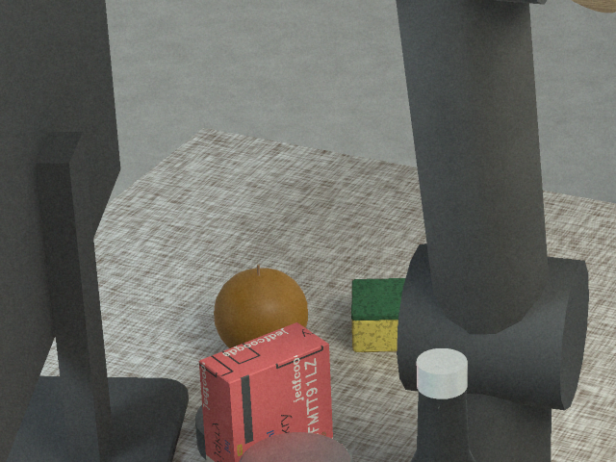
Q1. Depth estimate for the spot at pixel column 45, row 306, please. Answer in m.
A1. 1.6 meters

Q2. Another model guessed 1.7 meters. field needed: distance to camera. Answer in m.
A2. 1.6 meters

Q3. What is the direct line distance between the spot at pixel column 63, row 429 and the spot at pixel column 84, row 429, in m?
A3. 0.07 meters

